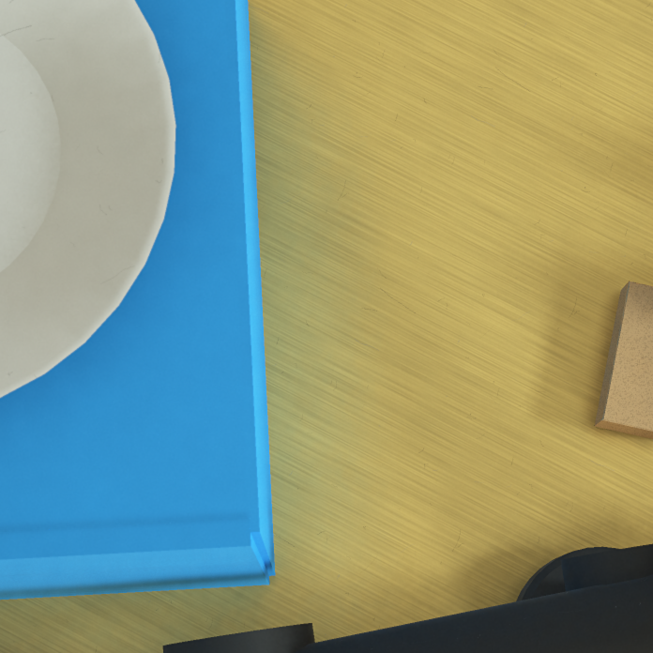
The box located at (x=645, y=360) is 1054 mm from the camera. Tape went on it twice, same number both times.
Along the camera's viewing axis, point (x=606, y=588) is 845 mm out.
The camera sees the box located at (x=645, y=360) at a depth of 1054 mm.
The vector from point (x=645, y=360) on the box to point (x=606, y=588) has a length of 239 mm.
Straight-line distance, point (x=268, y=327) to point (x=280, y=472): 87 mm.
